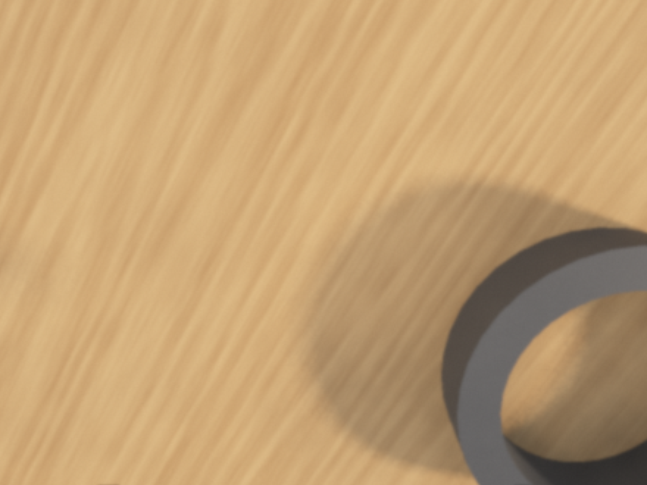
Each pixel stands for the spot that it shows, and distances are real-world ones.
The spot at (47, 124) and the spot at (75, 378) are 8.9 centimeters apart.
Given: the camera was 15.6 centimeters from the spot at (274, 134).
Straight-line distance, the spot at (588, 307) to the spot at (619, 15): 9.2 centimeters.
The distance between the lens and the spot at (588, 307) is 16.8 centimeters.
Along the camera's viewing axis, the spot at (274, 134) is 15.6 centimeters out.
